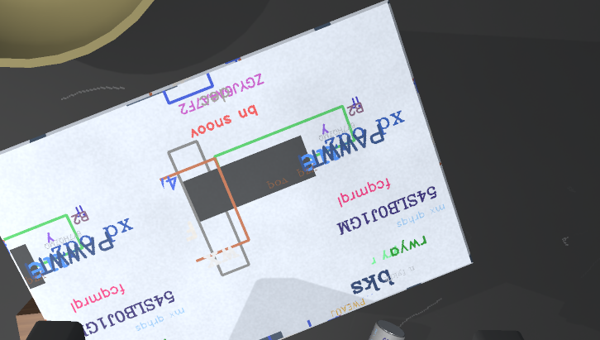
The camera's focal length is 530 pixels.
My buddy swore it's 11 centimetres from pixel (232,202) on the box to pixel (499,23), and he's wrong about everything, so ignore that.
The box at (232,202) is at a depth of 14 centimetres.
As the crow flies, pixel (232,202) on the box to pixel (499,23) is 15 centimetres.
